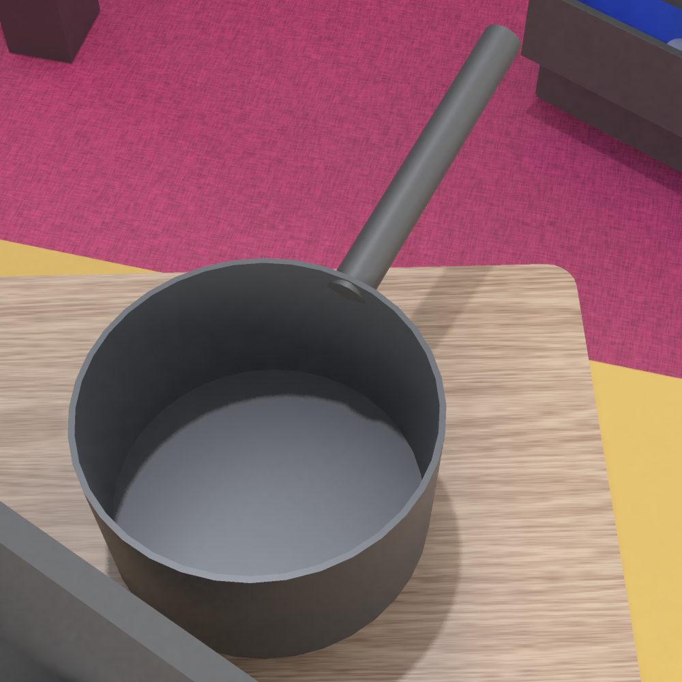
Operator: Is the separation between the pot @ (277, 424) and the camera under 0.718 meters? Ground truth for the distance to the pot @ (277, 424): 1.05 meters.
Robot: No
